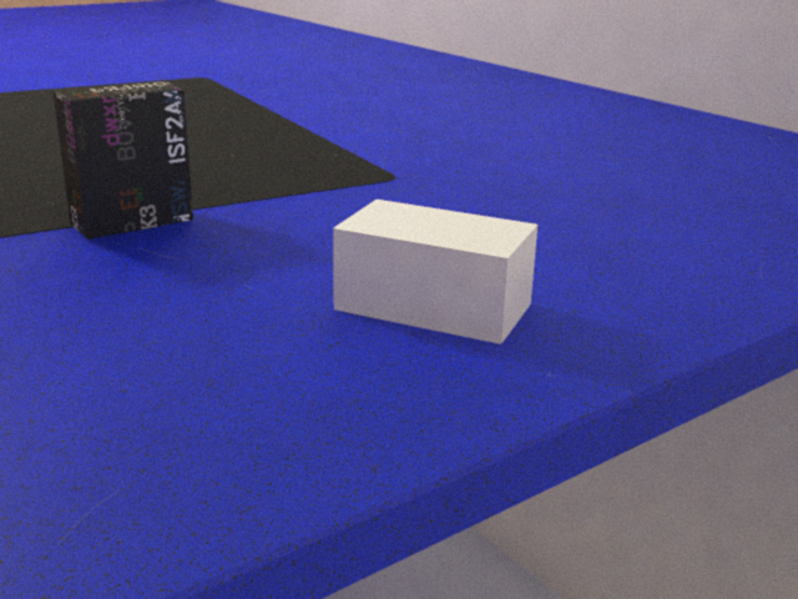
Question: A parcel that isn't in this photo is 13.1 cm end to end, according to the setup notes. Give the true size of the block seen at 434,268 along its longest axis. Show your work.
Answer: Distance from the camera ≈ 45.3 cm
Endpoints: (333, 255), (531, 286)
Span in the image = sqrt((531 - 333)^2 + (286 - 255)^2) = 200 px
Focal length ≈ 910 px
Real span = distance from the camera * span in the image / focal length = 45.3 * 200 / 910 = 10.0 cm
